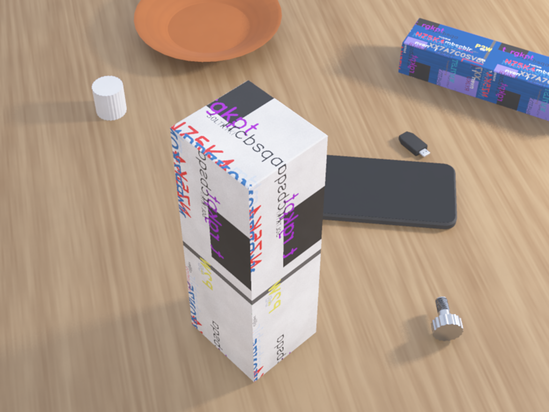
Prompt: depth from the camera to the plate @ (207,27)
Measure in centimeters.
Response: 99.9 cm

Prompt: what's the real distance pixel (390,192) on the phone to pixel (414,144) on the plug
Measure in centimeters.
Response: 6.9 cm

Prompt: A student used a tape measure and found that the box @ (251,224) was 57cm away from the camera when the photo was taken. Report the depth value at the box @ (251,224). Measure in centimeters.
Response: 57 cm

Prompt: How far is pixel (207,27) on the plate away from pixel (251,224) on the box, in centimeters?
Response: 47.1 cm

